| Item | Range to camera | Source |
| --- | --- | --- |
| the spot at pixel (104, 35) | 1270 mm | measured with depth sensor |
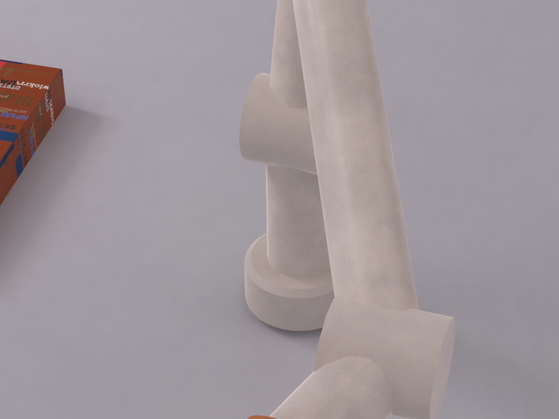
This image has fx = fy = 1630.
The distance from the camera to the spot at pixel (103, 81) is 1221 mm.
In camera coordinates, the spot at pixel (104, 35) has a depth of 1270 mm.
